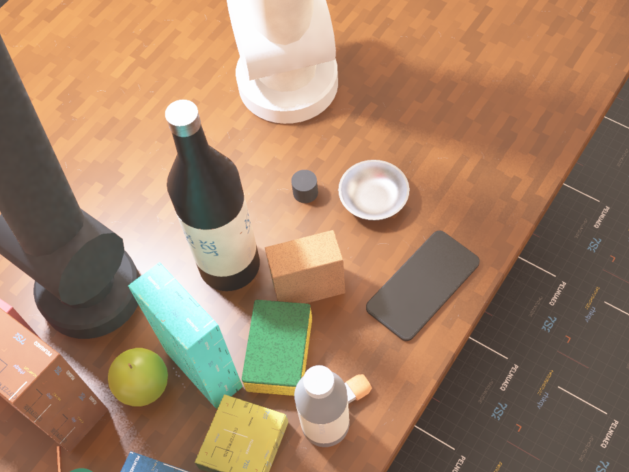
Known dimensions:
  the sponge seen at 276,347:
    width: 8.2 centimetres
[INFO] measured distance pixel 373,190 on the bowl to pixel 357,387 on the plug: 32.4 centimetres
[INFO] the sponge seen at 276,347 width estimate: 8.2 centimetres
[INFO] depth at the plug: 114.3 centimetres
